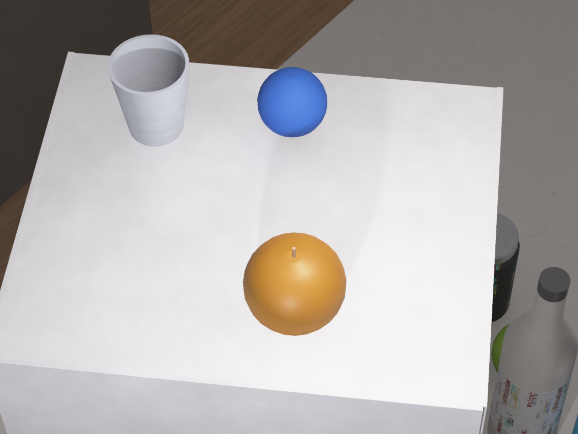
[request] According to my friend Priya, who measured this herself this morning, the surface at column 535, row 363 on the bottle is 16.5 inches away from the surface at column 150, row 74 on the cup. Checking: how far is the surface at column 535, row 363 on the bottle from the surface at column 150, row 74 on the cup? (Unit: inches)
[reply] Straight line: 16.5 inches.
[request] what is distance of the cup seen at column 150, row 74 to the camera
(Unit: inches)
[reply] 39.9 inches.
